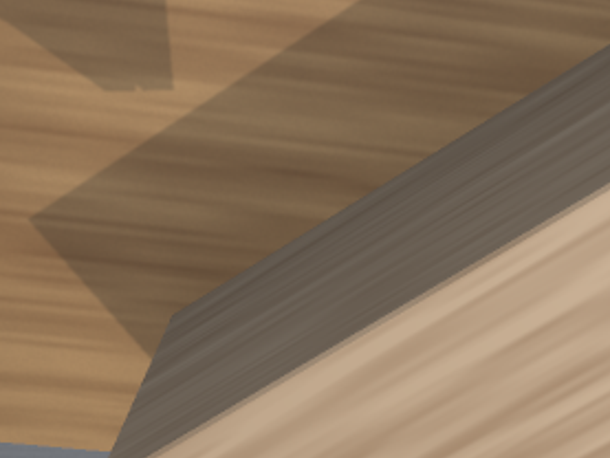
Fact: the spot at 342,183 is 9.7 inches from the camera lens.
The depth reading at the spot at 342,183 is 9.7 inches.
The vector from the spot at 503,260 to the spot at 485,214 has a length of 0.7 inches.
